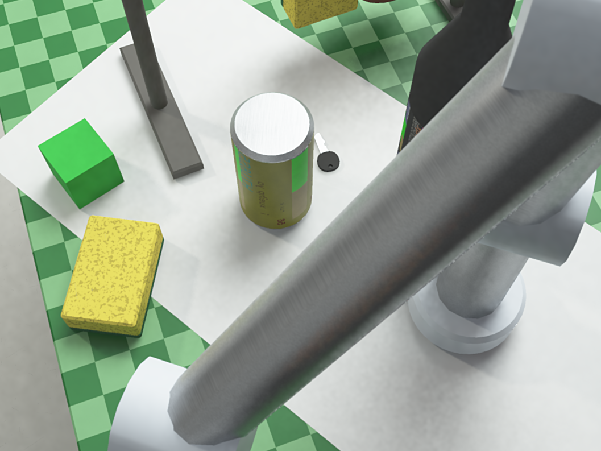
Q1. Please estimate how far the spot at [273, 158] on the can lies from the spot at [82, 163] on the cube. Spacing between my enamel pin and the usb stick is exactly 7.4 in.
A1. approximately 7.3 in

